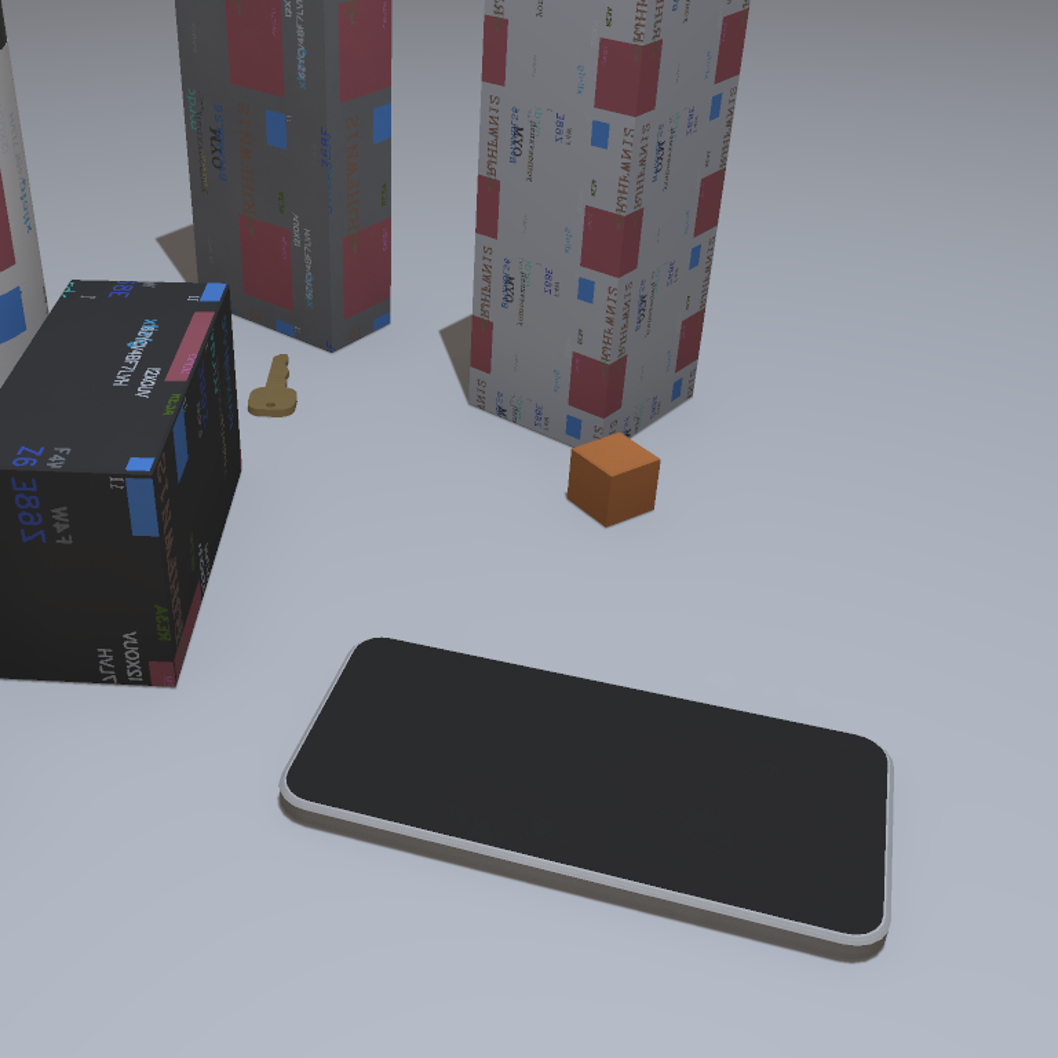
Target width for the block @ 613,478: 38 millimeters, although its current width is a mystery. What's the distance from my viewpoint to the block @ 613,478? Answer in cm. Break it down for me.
Real size ~ 3.1 cm
Edge pixels: (569, 476), (656, 484)
Size in pixels = sqrt((656 - 569)**2 + (484 - 476)**2) = 87 px
Focal length ~ 1340 px
Depth = focal length * real size / size in pixels = 1340 * 3.1 / 87 = 47.7 cm
